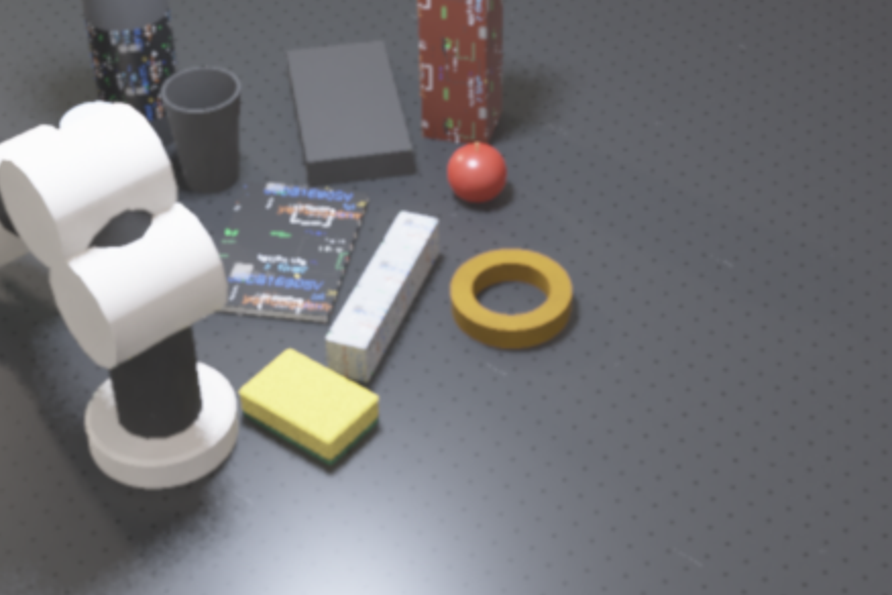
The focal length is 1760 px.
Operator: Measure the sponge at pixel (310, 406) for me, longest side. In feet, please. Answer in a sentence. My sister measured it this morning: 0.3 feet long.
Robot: It's 0.3 feet.
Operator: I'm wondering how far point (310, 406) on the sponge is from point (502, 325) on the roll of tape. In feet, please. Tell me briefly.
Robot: Straight line: 0.5 feet.
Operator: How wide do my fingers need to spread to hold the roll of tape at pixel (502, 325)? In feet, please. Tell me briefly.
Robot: 0.3 feet wide.
